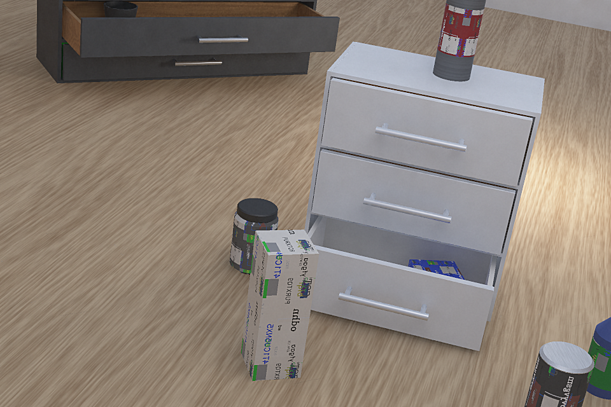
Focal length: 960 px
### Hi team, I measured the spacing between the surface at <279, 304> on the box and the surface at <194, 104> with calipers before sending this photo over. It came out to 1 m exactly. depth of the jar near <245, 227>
The distance from the camera to the jar near <245, 227> is 1.4 m.

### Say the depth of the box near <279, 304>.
Along the camera's viewing axis, the box near <279, 304> is 1.2 m out.

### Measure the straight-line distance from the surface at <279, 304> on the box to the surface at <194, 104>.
As the crow flies, the surface at <279, 304> on the box to the surface at <194, 104> is 1 m.

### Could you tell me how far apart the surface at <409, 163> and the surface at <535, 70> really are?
The surface at <409, 163> and the surface at <535, 70> are 1.5 m apart.

